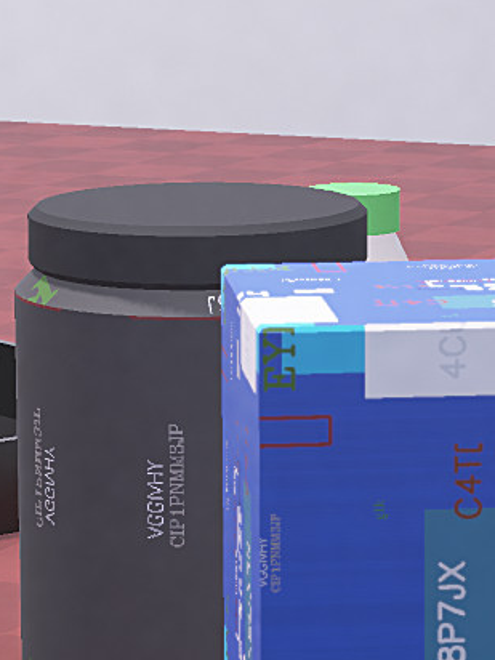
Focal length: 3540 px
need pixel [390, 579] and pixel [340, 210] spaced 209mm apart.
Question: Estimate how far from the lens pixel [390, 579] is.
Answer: 550mm

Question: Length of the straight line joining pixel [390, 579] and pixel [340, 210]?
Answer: 286mm

